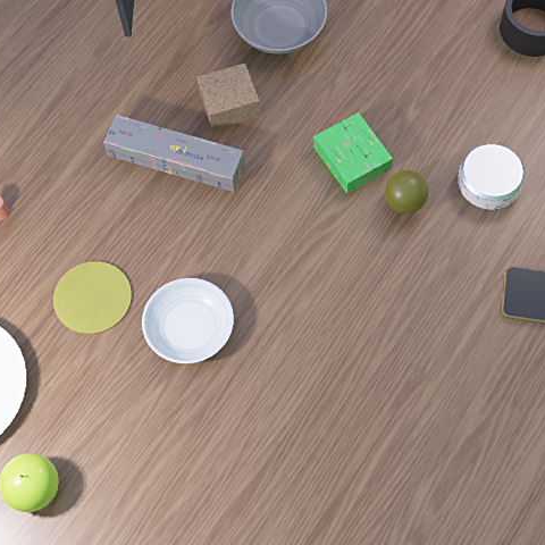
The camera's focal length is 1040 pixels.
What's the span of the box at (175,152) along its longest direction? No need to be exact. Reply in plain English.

The true length of the box at (175,152), not its pixel size, is 0.2 metres.

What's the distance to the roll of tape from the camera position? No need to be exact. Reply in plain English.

Relative to the camera, the roll of tape sits at a depth of 1.4 metres.

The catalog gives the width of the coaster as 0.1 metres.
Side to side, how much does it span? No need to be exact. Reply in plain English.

Edge to edge, the coaster spans 0.1 metres.

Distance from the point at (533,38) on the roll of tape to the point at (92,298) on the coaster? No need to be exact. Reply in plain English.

Measured point to point, the point at (92,298) on the coaster and the point at (533,38) on the roll of tape are 0.7 metres apart.

